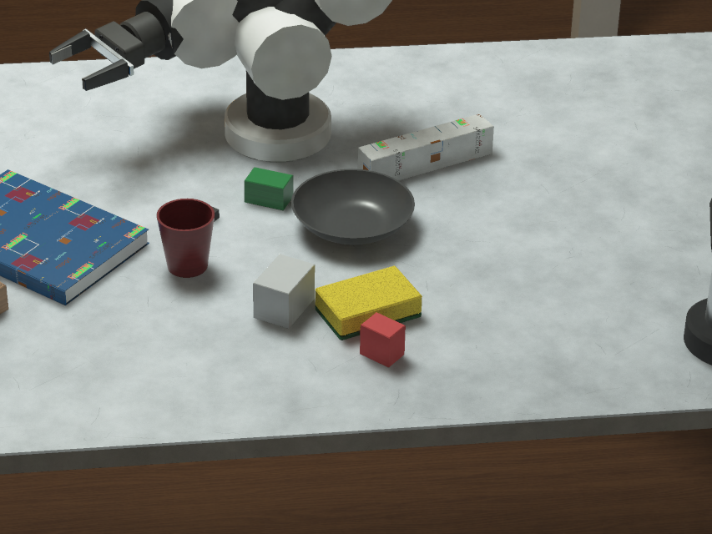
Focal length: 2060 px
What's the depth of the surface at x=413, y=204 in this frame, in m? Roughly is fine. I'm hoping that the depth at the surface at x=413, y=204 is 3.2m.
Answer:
Roughly 2.6m.
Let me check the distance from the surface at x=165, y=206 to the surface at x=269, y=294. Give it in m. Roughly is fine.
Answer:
They're about 0.2m apart.
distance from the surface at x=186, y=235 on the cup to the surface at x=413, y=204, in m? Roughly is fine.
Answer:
Straight line: 0.3m.
